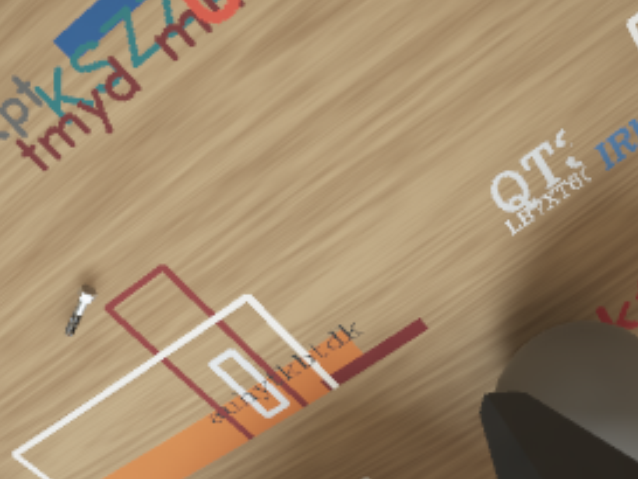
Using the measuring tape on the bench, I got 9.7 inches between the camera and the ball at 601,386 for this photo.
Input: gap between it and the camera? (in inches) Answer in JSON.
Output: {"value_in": 9.7}
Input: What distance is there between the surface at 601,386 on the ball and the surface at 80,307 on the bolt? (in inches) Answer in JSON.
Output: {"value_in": 7.3}
